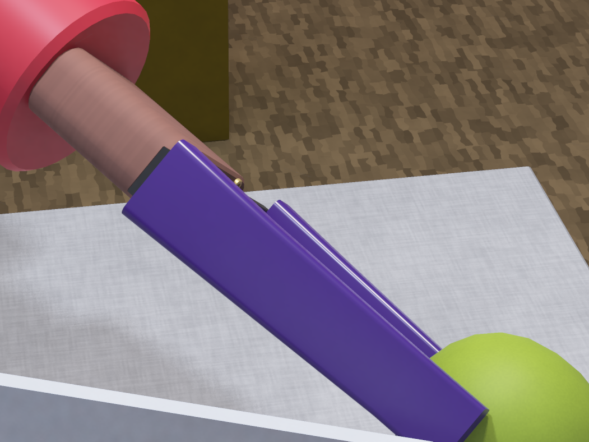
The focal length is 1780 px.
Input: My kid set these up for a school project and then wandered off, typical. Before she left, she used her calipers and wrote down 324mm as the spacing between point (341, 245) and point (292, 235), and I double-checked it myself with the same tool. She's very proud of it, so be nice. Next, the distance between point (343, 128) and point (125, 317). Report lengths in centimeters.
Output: Approximately 206.9 centimeters
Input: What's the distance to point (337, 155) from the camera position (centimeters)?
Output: Approximately 305.2 centimeters
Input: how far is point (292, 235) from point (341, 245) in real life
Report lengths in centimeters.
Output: 32.4 centimeters
